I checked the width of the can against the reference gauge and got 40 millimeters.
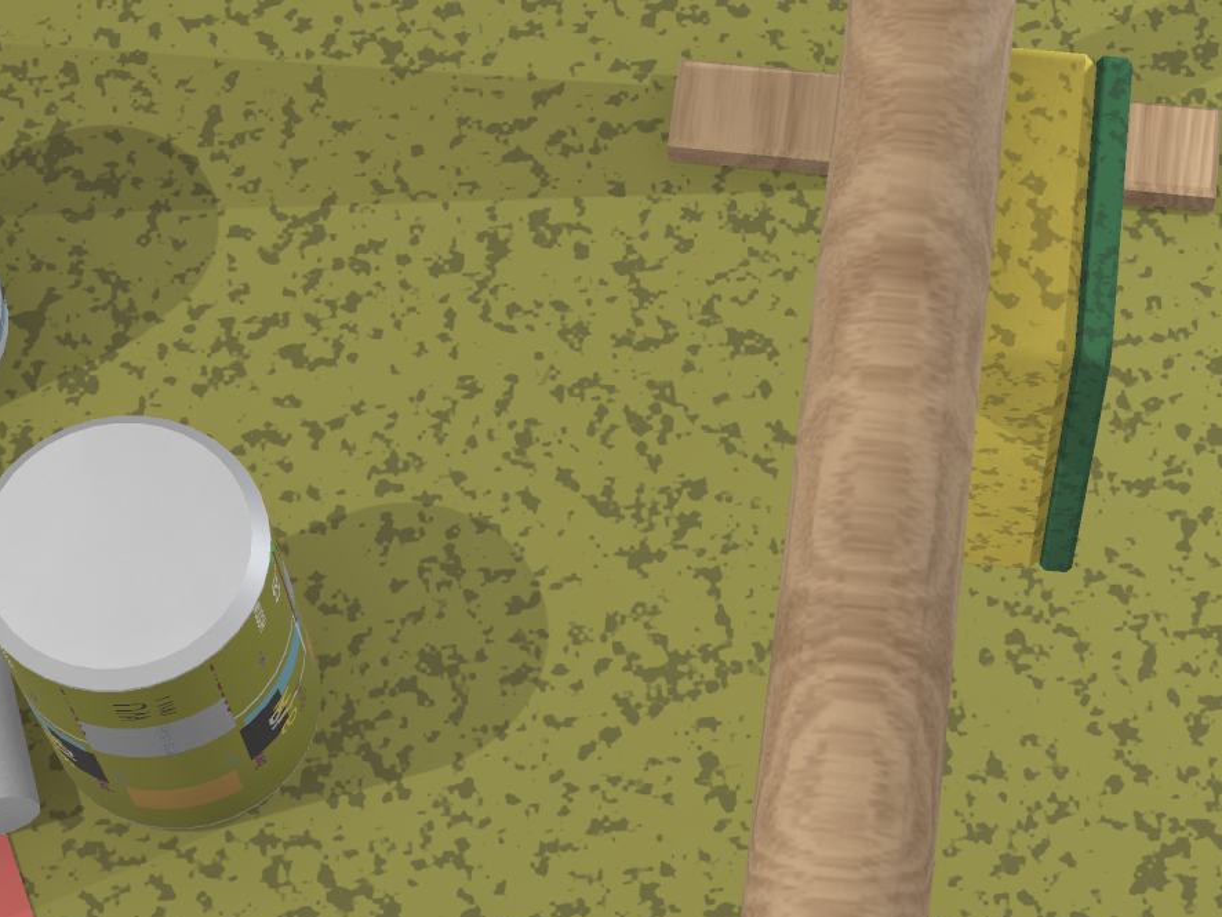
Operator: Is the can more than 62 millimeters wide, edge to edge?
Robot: No.
